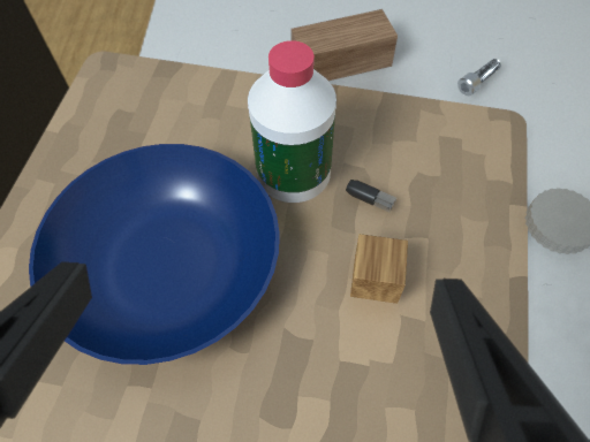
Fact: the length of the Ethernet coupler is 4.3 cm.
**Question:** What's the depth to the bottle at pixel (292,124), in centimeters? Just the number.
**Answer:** 36.8

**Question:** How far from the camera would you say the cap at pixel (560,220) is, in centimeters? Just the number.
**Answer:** 42.1

